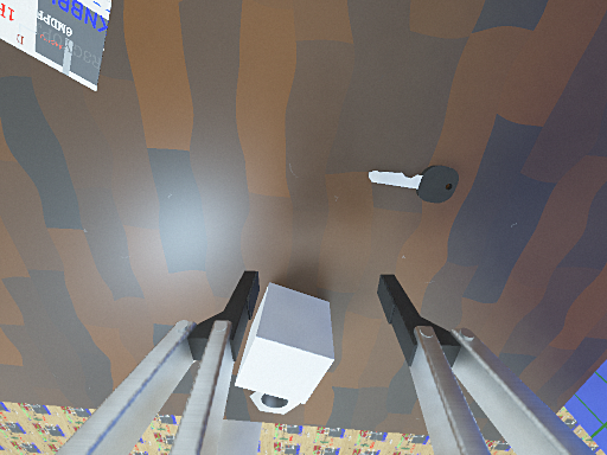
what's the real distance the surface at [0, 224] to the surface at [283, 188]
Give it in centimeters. roughly 20.1 cm
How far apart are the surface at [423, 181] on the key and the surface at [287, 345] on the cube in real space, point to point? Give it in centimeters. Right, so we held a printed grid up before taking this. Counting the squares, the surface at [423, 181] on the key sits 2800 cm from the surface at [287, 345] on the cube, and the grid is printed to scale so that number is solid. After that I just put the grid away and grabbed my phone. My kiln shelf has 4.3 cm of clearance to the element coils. 2800 cm can't be right. It looks like about 12.5 cm.
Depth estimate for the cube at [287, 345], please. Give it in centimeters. Roughly 13.9 cm.
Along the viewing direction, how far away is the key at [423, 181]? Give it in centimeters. 14.2 cm from the camera.
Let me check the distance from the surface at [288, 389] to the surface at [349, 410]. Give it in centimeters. 13.7 cm or so.
